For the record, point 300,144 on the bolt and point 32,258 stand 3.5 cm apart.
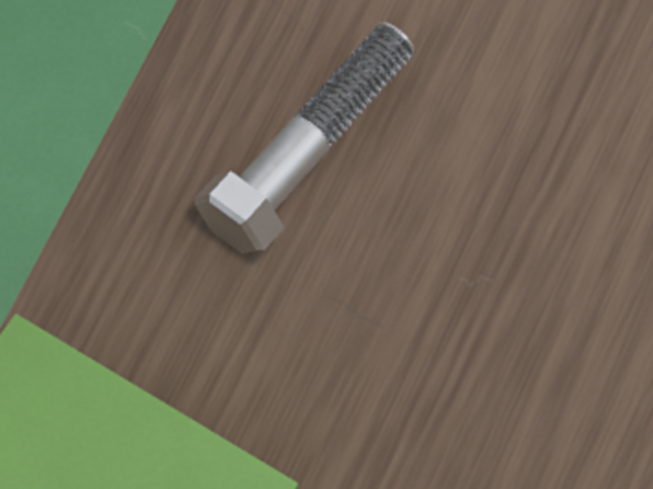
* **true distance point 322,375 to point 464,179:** 3.1 cm
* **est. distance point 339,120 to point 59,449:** 5.9 cm
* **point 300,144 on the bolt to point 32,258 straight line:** 3.5 cm
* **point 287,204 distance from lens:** 42.4 cm
